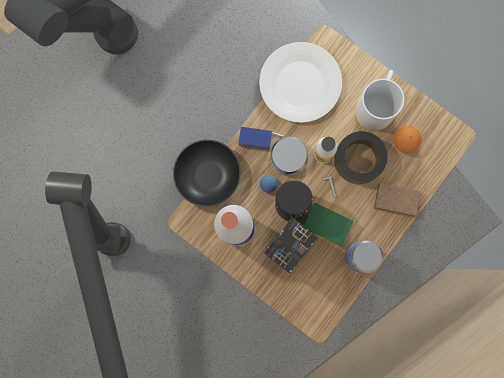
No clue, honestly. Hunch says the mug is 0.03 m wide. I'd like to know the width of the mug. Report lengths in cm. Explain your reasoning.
Depth ≈ 136.4 cm
Edge pixels: (361, 124), (396, 83)
Size in pixels = √((396 − 361)² + (124 − 83)²) = 54 px
Focal length ≈ 620 px
Real size = depth × size in pixels ÷ focal length = 136.4 × 54 ÷ 620 = 11.9 cm
